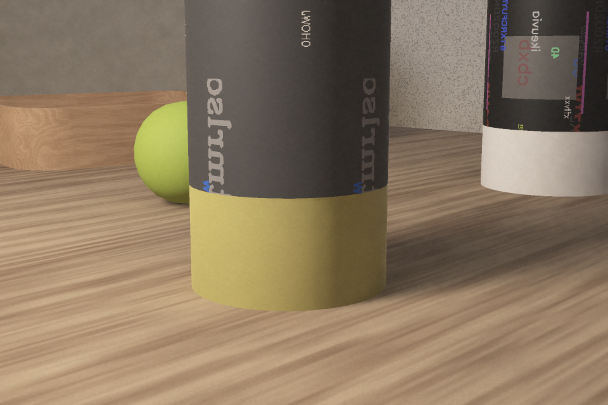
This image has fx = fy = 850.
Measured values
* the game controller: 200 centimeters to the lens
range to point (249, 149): 28.7 centimeters.
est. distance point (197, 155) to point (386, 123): 7 centimeters.
